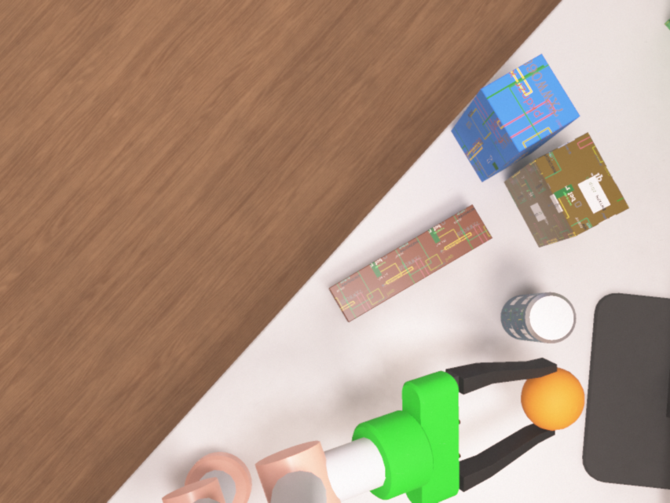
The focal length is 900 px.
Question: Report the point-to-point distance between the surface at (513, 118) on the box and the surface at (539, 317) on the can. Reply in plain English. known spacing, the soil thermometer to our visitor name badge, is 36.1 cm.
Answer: The segment joining the surface at (513, 118) on the box and the surface at (539, 317) on the can has a length of 20.8 cm.

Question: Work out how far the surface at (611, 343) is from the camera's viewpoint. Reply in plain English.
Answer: The camera sees the surface at (611, 343) at a depth of 105.2 cm.

